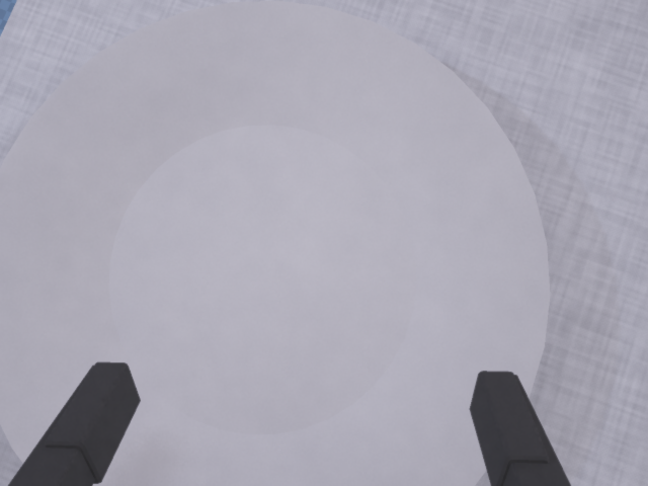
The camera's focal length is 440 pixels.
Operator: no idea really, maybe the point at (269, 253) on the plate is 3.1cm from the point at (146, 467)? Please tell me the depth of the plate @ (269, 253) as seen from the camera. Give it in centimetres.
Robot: 20 cm
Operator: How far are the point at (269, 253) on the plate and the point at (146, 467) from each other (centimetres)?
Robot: 10.4 cm
